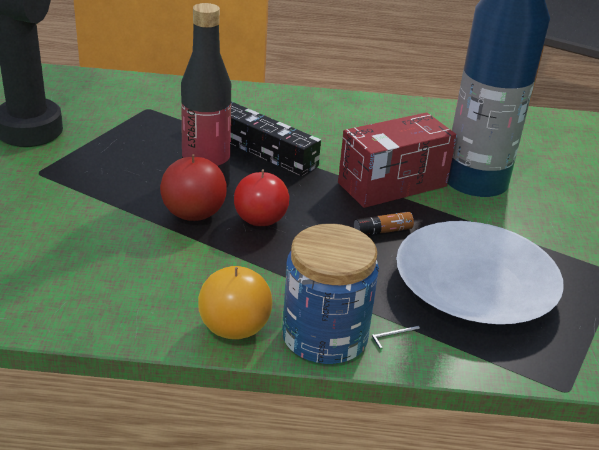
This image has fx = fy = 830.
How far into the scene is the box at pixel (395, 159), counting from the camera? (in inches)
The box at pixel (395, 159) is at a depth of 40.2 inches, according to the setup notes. 40.2 inches
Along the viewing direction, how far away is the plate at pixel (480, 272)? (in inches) 37 inches
